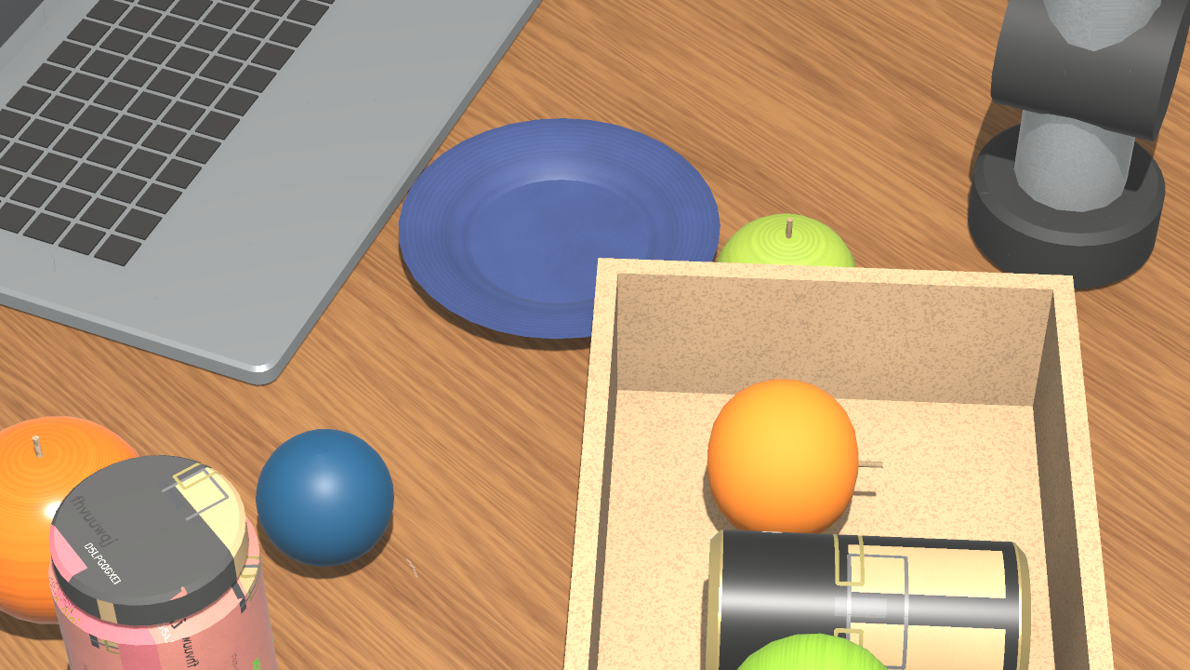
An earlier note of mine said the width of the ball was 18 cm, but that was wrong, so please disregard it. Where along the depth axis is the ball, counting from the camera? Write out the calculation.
Real size ≈ 5.6 cm
Endpoints: (256, 497), (393, 497)
Size in pixels = 393 - 256 = 137 px
Focal length ≈ 2540 px
Depth = focal length × real size / size in pixels = 2540 × 5.6 / 137 = 103.8 cm
